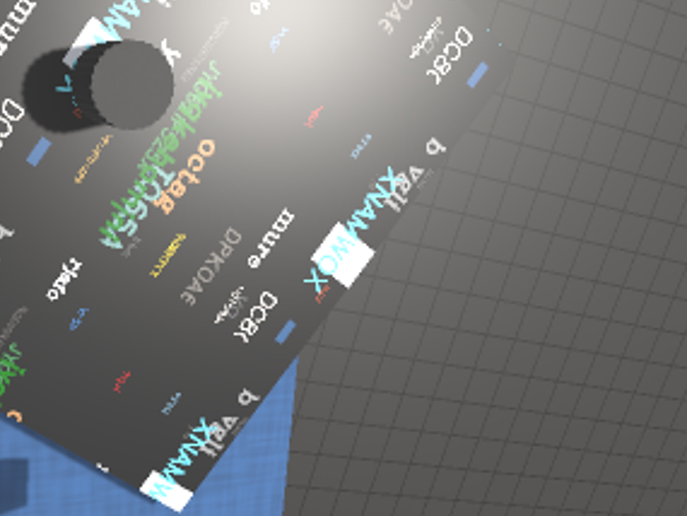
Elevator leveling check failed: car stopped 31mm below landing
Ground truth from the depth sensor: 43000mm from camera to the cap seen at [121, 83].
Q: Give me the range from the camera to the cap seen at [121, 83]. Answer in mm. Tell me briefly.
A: About 160mm, going by the photo. Is 43000mm a typo?
